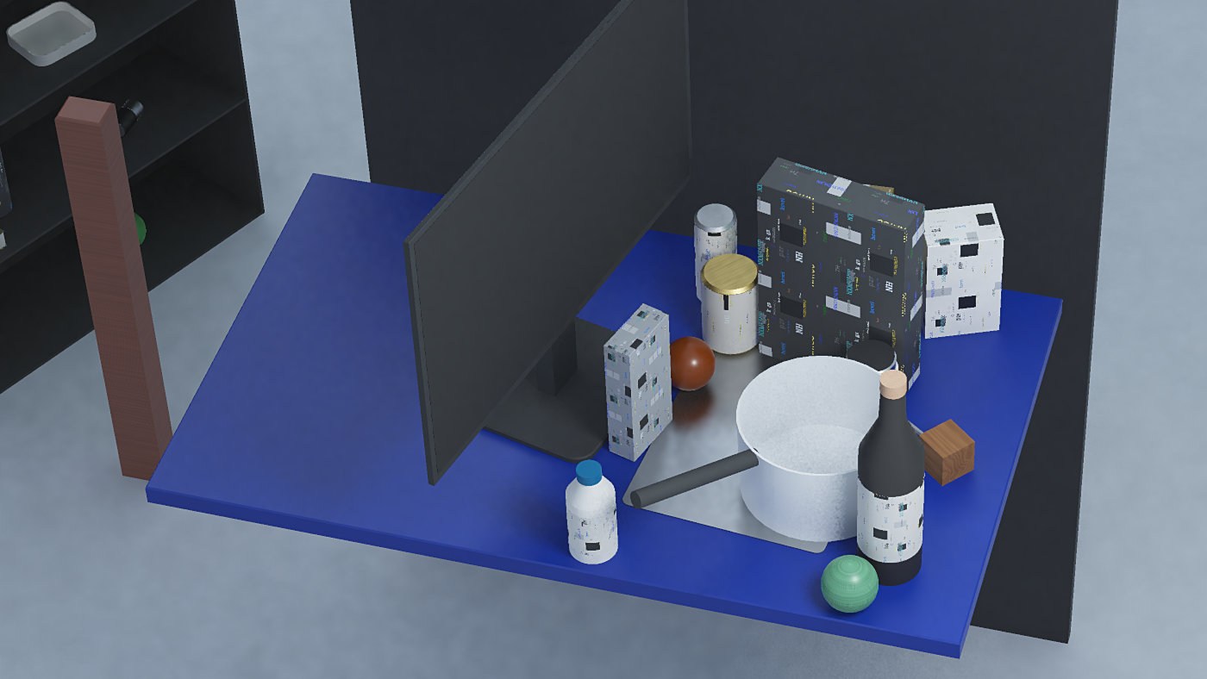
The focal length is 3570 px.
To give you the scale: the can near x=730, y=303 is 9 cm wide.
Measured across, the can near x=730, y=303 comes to 9 cm.
